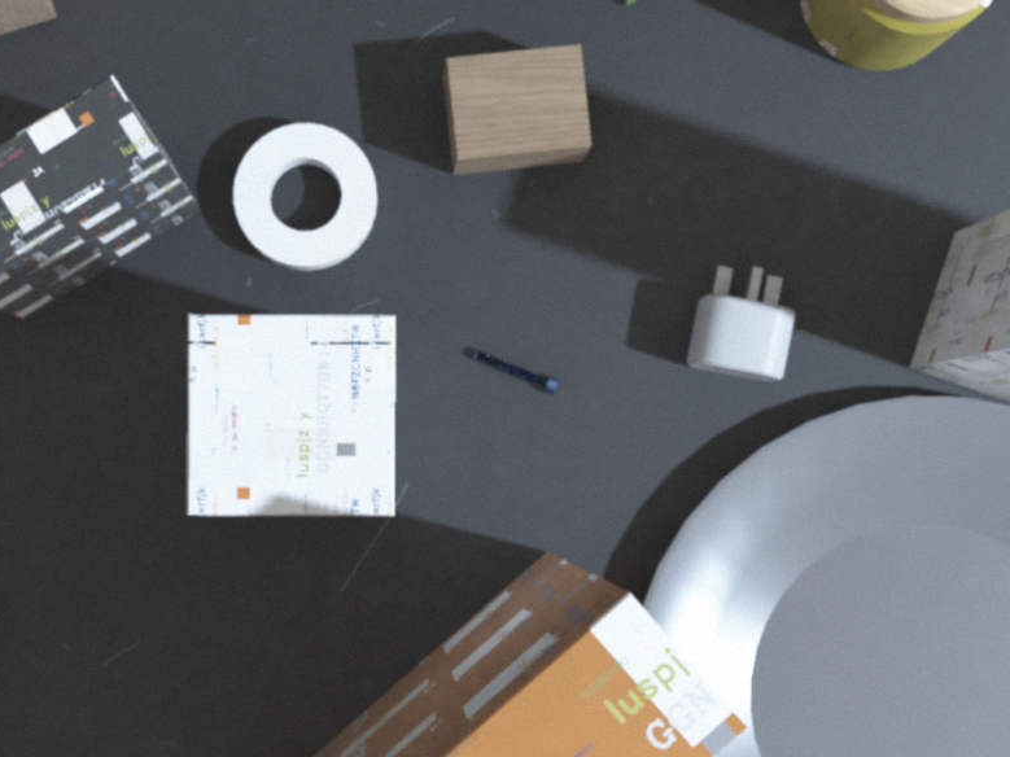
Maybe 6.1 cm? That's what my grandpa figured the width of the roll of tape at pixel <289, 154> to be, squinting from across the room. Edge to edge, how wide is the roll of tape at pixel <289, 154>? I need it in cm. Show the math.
Distance ≈ 89.4 cm
Endpoints: (234, 196), (375, 196)
Apparent size = 375 − 234 = 141 px
Focal length ≈ 2080 px
True size = distance × apparent size / focal length = 89.4 × 141 / 2080 = 6.1 cm
